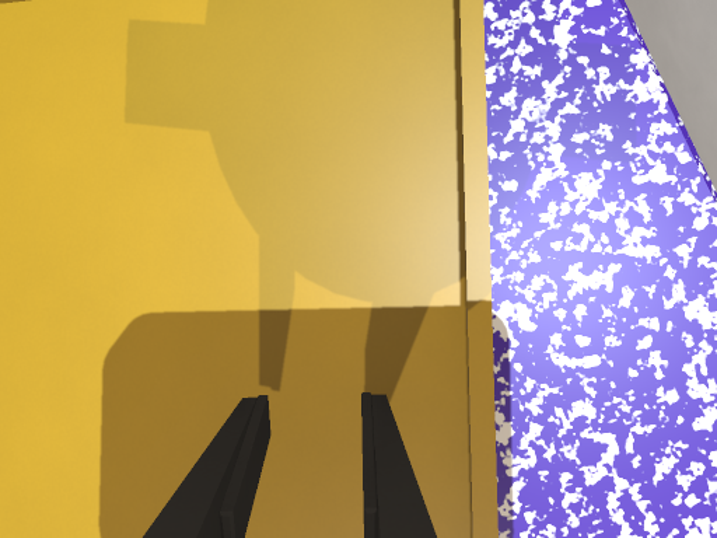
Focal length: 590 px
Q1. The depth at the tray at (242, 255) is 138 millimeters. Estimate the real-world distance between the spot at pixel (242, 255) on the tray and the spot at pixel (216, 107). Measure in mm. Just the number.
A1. 37

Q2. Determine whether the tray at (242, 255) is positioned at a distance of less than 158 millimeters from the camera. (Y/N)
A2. Y

